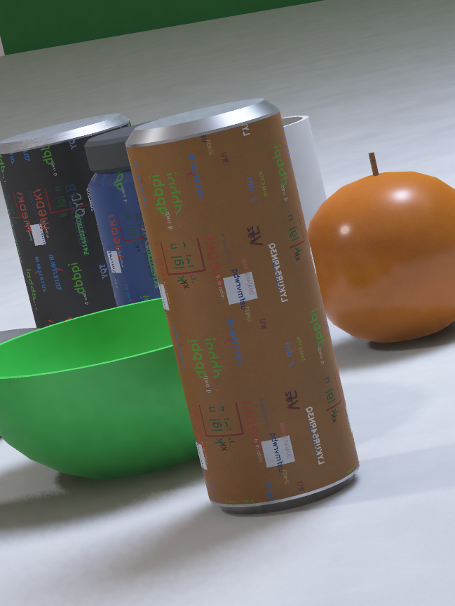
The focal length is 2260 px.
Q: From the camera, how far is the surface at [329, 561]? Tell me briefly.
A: I'd say 68.4 centimetres.
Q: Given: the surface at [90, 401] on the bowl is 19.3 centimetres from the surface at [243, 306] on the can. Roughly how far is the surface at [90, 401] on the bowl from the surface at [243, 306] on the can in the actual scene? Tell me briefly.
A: Straight line: 19.3 centimetres.
